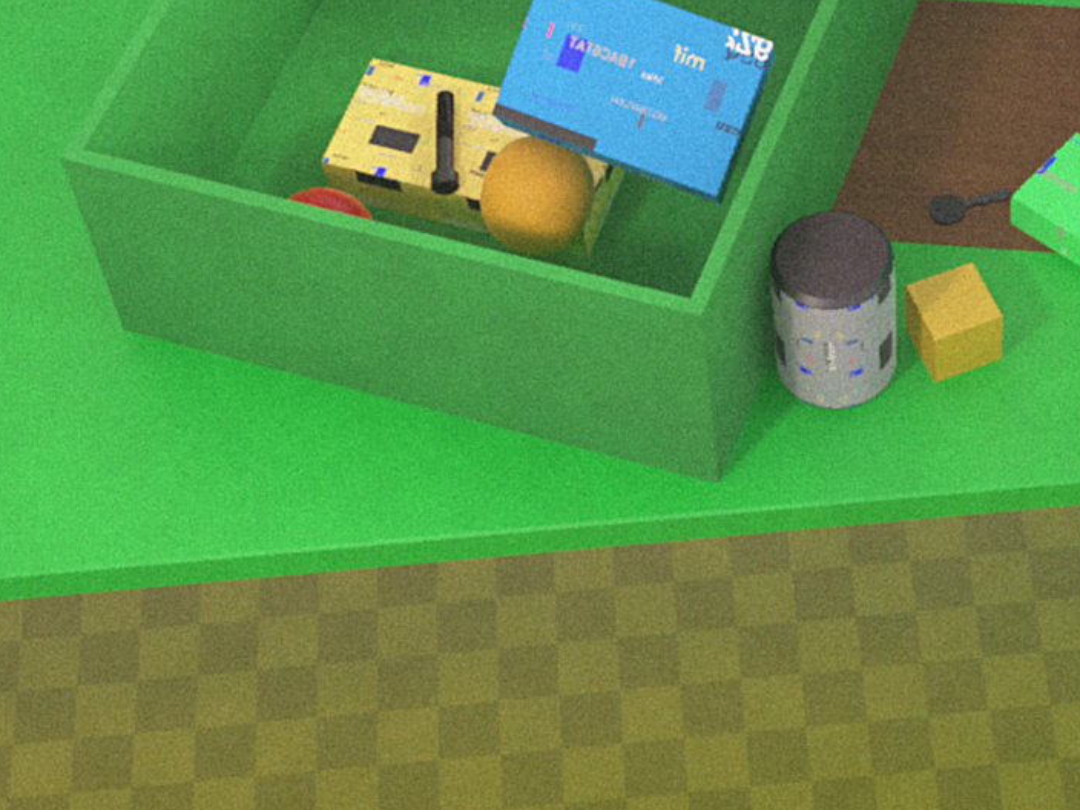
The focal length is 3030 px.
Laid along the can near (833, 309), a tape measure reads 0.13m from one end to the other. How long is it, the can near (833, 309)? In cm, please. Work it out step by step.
Real size ≈ 13.0 cm (as stated)
Answer: 13.0 cm
